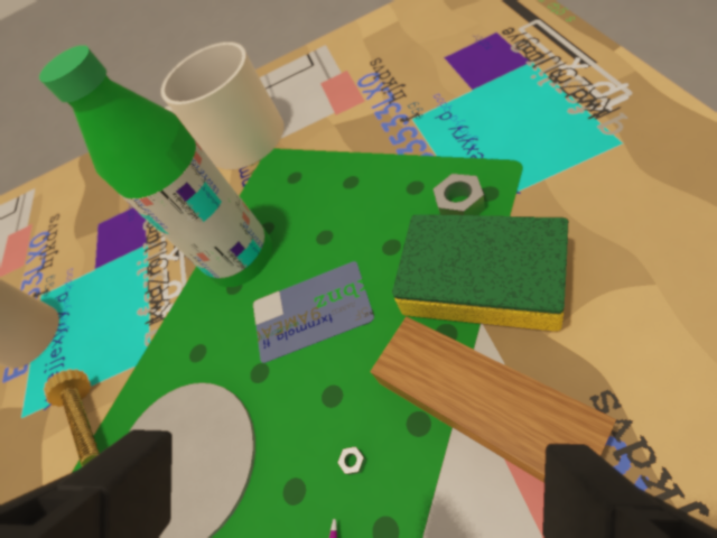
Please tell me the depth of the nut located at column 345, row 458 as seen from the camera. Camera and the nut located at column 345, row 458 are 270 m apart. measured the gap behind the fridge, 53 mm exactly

I think there's been a mix-up: it looks like 266 mm, not 270 m.

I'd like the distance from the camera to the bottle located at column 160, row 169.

about 273 mm

